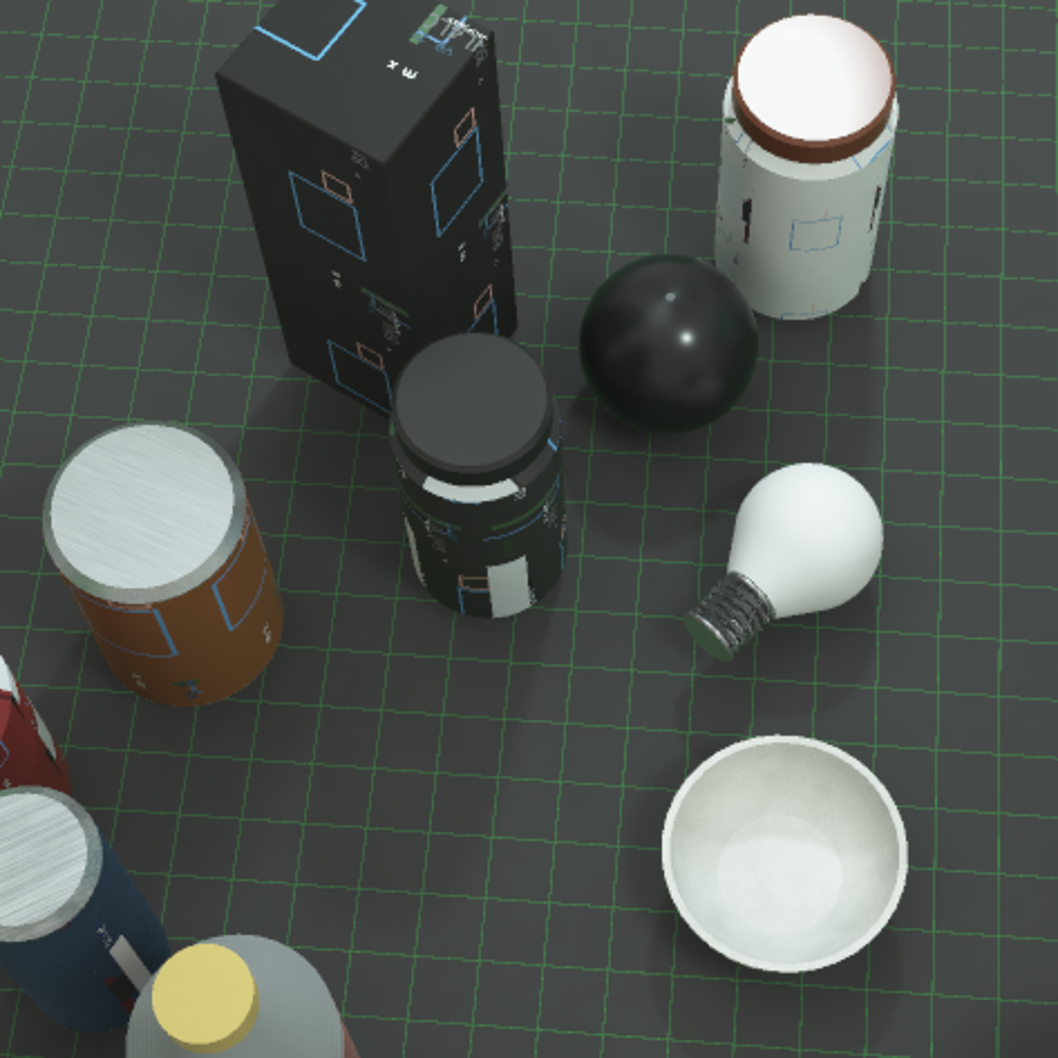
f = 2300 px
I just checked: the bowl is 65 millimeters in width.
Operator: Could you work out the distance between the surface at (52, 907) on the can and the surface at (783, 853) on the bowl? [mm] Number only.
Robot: 204
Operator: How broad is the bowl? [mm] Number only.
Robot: 65
